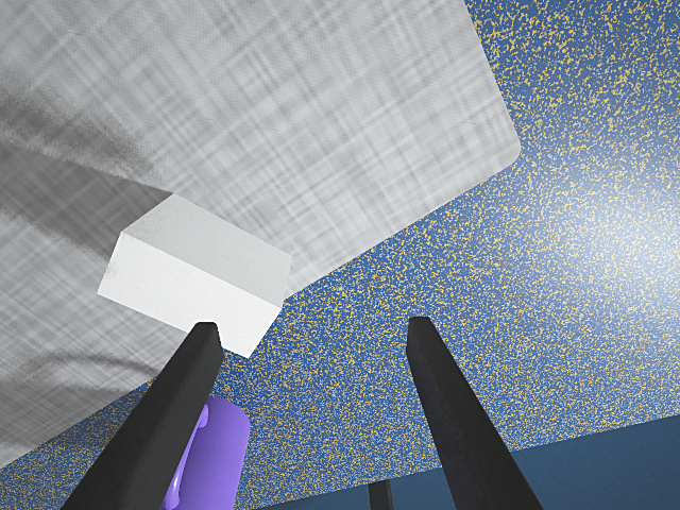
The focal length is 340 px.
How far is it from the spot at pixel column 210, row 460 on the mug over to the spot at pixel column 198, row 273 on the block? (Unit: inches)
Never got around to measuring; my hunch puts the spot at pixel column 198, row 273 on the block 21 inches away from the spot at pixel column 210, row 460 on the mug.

7 inches

